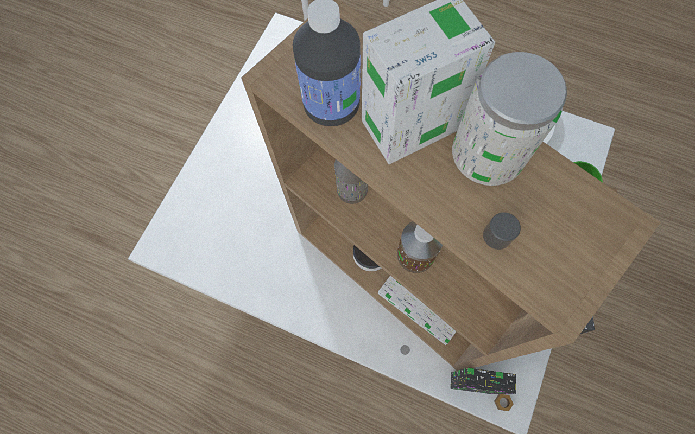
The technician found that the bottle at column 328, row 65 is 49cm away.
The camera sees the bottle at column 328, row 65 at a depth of 49cm.
